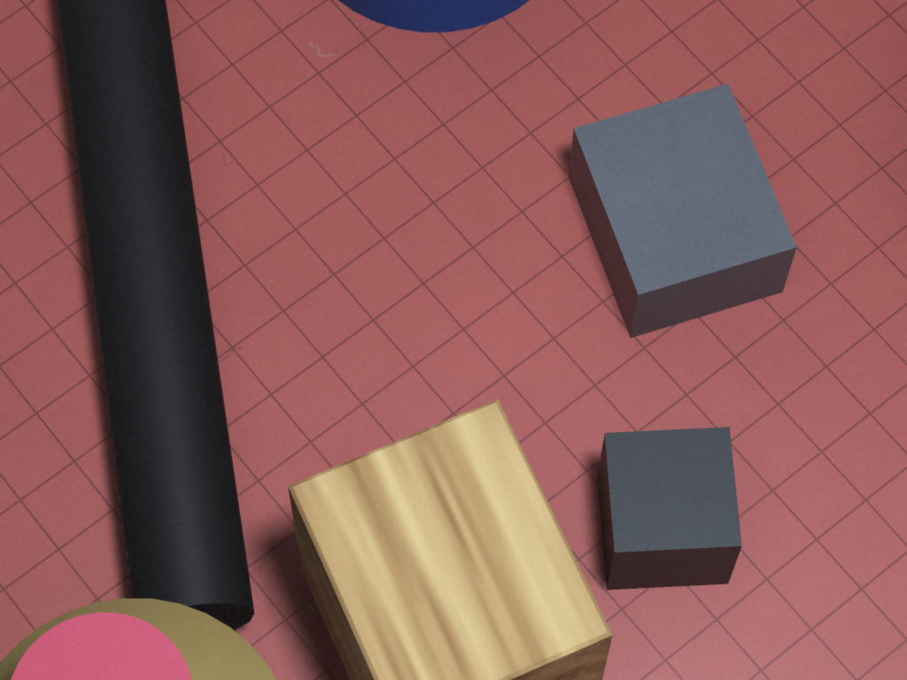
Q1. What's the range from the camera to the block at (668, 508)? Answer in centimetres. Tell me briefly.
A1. Estimated at 52.2 centimetres.

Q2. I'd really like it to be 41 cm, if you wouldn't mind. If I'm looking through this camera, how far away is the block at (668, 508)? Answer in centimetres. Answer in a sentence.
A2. It's 52.2 centimetres away.

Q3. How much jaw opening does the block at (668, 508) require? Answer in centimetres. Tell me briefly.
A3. About 3 centimetres across.

